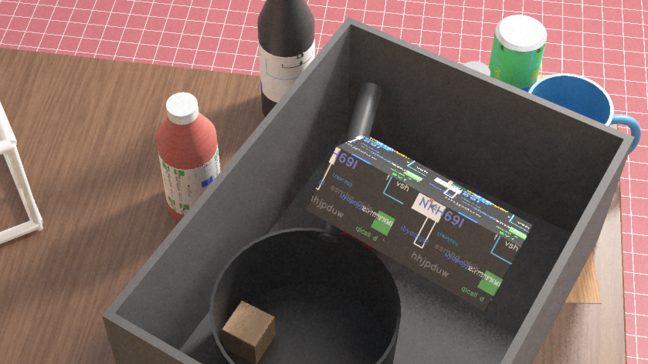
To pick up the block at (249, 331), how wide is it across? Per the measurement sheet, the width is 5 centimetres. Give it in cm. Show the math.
Physical size ≈ 5.0 cm (your figure)
So the width is 5.0 cm.
